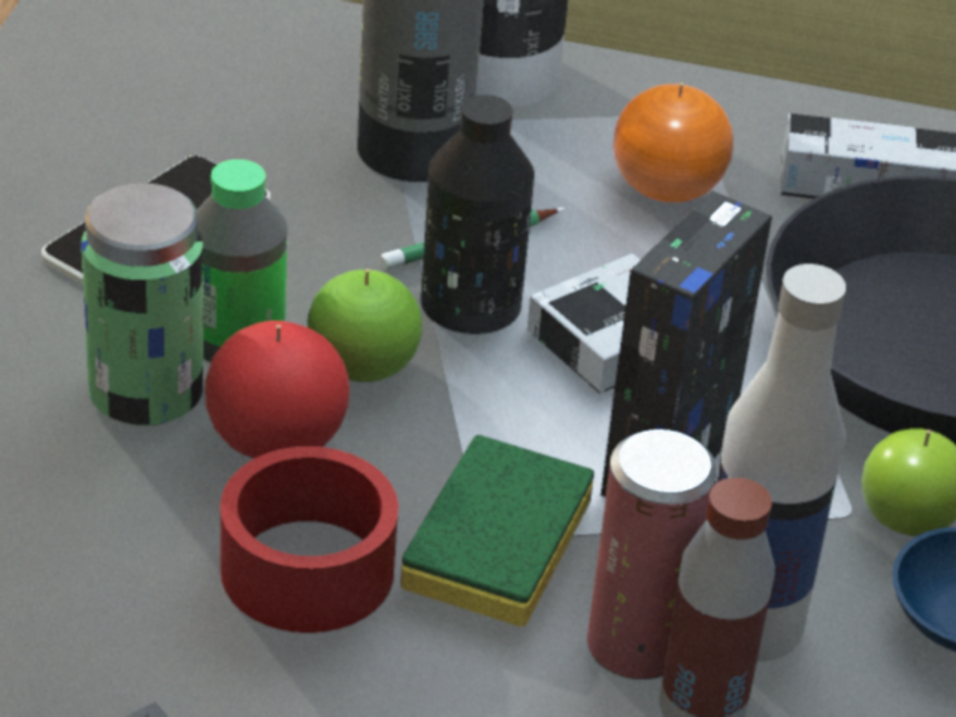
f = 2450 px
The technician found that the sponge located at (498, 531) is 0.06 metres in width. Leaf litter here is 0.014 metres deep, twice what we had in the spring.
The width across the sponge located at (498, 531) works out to 0.06 metres.
